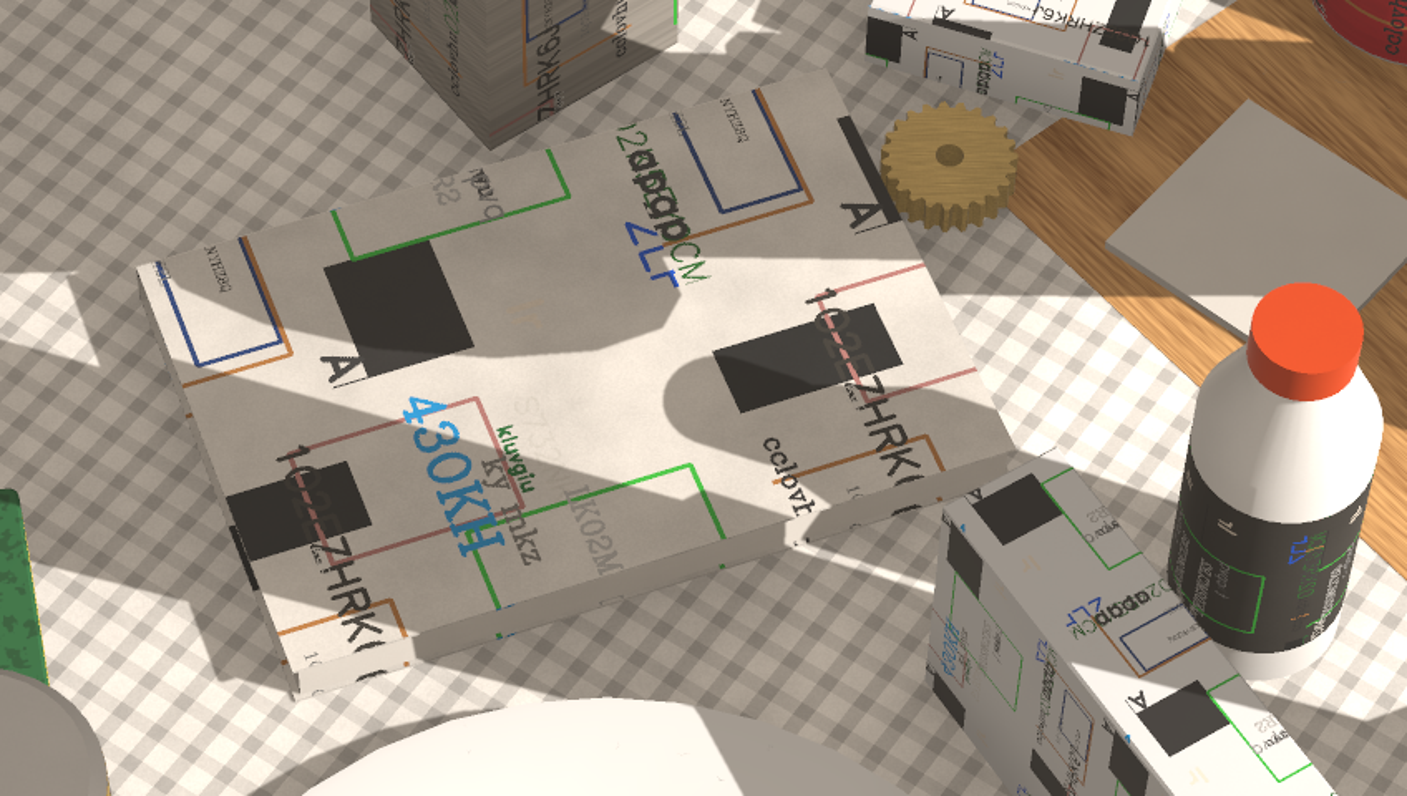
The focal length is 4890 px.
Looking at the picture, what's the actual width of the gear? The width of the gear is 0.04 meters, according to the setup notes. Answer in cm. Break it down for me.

Physical size = 4.0 cm, as given
No estimate is needed, so the answer is 4.0 cm.
